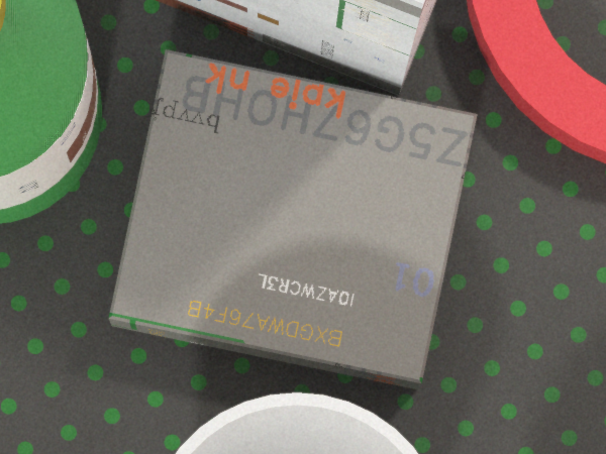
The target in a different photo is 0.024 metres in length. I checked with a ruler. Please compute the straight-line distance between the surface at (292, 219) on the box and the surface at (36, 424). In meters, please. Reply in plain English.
0.09 metres or so.

